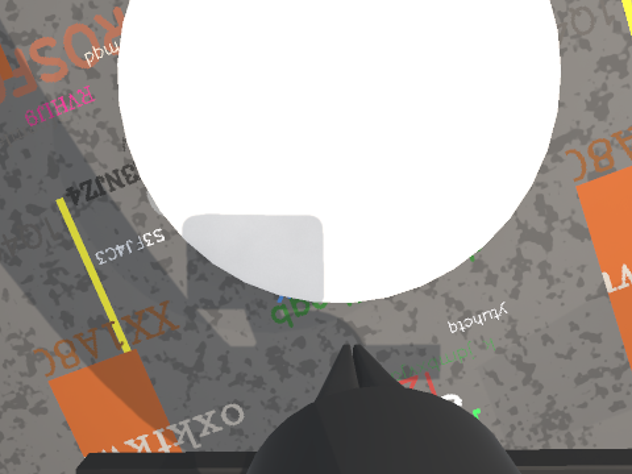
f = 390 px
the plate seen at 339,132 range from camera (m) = 0.217
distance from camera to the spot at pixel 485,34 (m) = 0.204
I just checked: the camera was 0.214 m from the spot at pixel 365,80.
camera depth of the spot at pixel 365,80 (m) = 0.214
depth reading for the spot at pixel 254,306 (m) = 0.234
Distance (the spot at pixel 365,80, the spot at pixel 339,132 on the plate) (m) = 0.031
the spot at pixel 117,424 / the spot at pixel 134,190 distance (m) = 0.148
